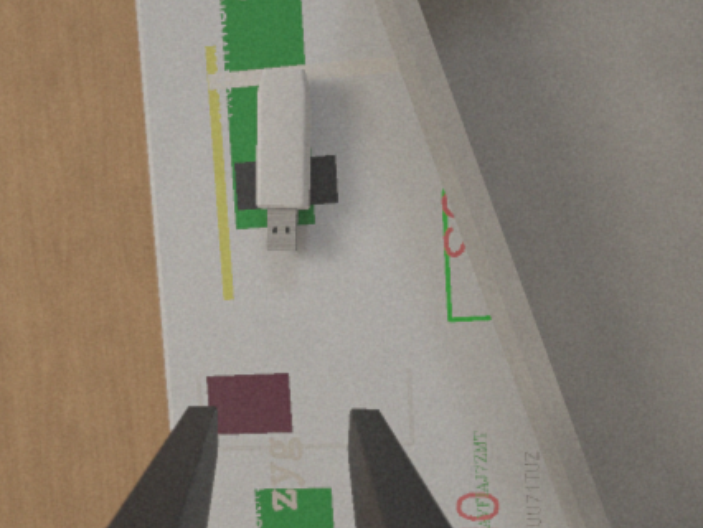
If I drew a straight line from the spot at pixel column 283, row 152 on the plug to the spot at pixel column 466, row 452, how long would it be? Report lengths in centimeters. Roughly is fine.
10
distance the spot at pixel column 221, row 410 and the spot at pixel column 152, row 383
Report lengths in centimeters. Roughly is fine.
70
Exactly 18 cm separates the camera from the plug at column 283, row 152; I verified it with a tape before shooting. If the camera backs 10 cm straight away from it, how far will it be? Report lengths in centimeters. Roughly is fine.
28
